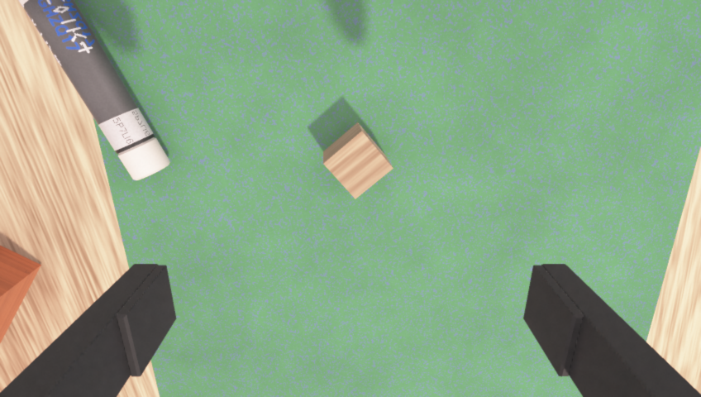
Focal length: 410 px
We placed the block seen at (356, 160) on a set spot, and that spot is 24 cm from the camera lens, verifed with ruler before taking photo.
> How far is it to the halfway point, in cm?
Going by the figure you gave, it's 12 cm.
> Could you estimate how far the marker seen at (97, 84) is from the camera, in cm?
22.3 cm from the camera.
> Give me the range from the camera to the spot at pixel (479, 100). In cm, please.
That's 26.2 cm.
